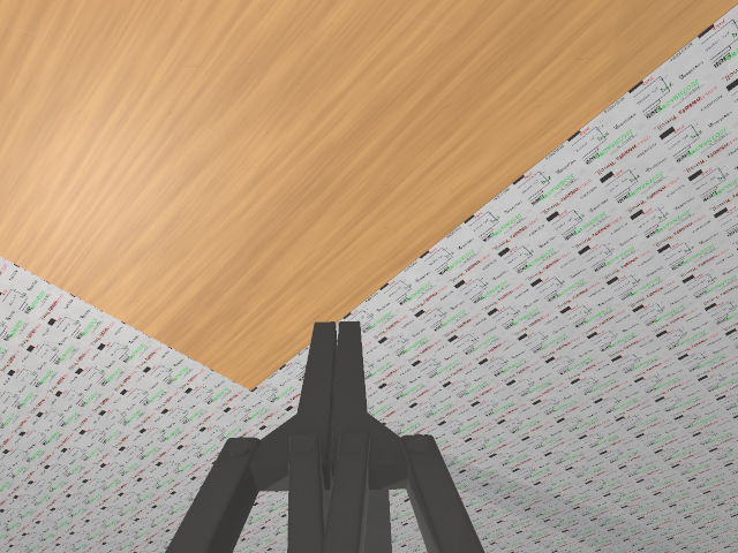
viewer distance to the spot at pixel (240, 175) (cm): 47.5
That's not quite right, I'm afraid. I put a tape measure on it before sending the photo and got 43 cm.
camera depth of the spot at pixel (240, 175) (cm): 43
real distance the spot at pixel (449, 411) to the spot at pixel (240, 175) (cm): 131.8
